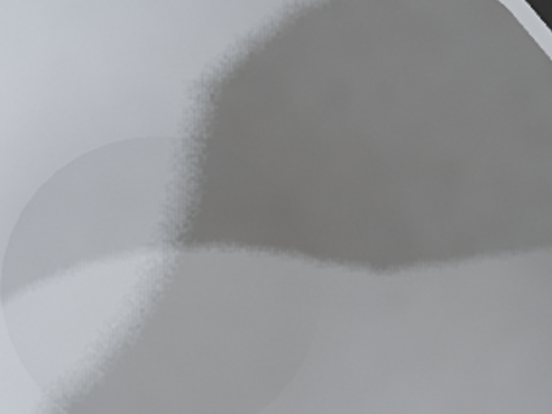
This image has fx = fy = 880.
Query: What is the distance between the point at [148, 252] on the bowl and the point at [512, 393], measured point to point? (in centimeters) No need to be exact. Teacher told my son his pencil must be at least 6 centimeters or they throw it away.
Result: 9 centimeters
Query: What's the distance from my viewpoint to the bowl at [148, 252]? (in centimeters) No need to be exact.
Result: 21 centimeters
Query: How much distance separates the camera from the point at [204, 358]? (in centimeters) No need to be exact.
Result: 22 centimeters
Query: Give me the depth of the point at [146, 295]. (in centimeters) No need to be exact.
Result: 21 centimeters
